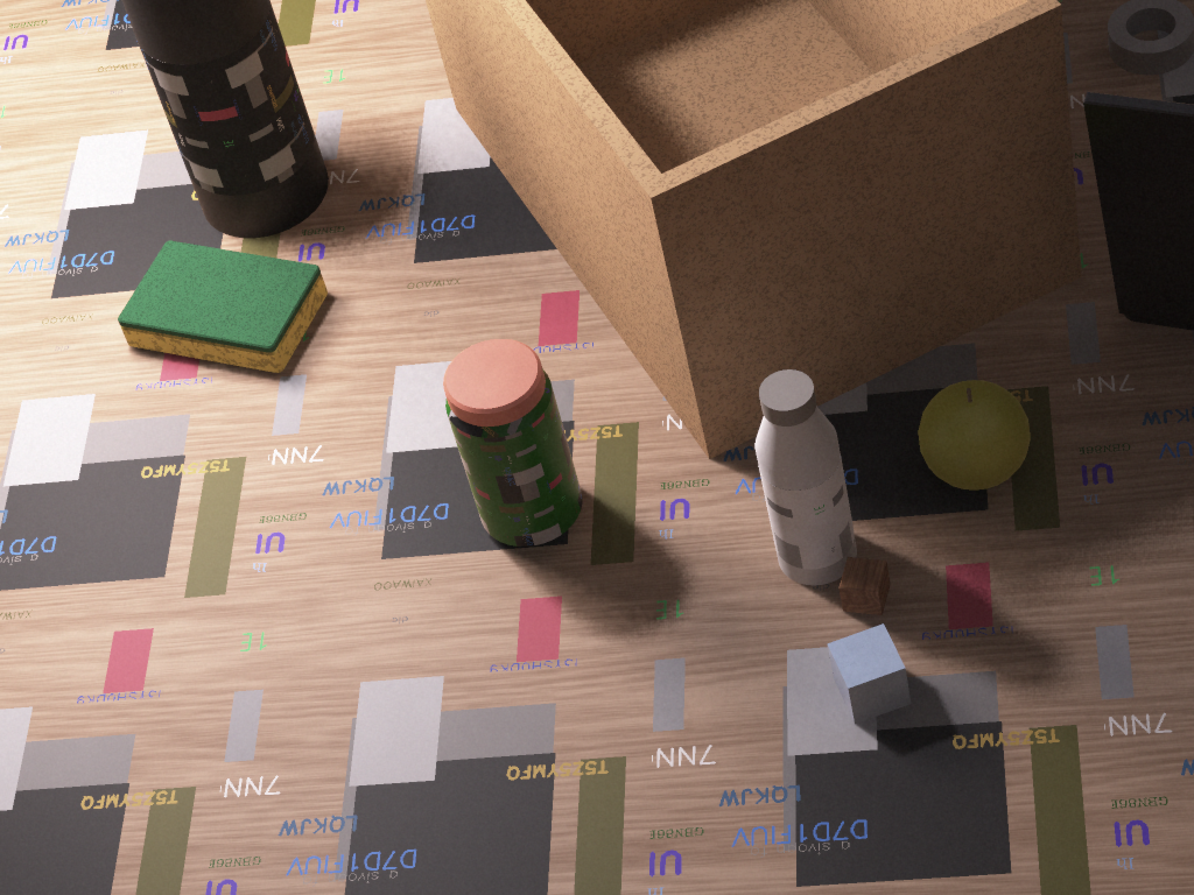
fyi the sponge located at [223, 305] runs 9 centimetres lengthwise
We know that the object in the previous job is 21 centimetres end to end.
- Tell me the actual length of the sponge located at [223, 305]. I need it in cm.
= 9
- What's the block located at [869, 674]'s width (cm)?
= 3
